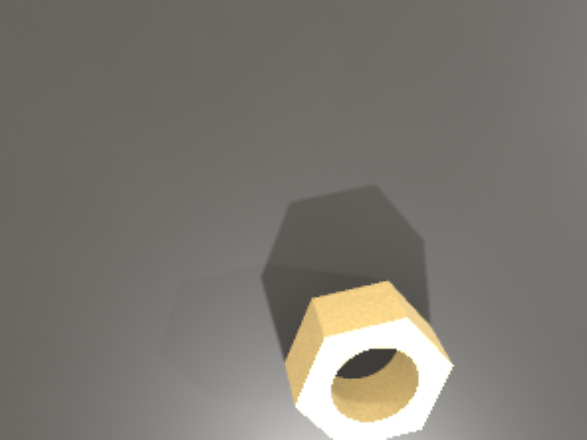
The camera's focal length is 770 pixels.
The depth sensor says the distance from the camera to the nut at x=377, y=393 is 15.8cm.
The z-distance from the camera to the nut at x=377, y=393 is 15.8cm.
